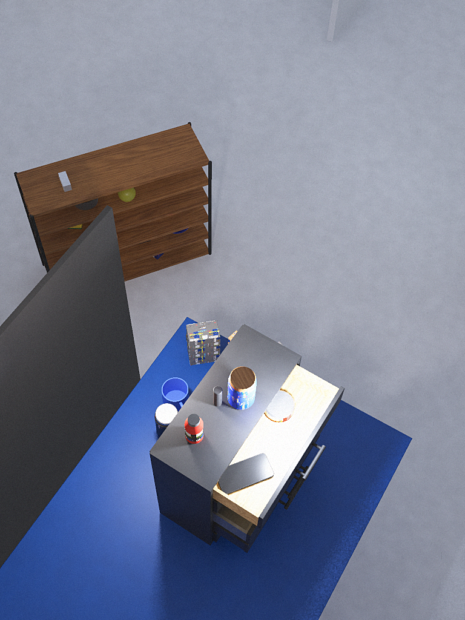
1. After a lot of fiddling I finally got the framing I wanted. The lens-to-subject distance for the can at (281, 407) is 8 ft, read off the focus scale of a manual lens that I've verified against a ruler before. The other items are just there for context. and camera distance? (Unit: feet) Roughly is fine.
8
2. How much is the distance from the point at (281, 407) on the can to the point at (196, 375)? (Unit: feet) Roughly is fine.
2
